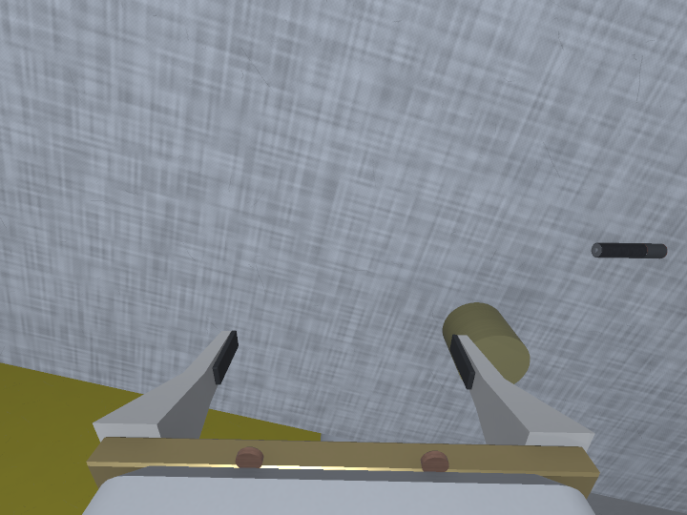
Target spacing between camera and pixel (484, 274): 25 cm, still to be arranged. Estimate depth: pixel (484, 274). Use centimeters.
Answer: 24.2 cm
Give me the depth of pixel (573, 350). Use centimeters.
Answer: 26.6 cm
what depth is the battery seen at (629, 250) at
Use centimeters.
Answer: 22.2 cm
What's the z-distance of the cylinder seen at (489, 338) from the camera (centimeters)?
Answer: 21.3 cm
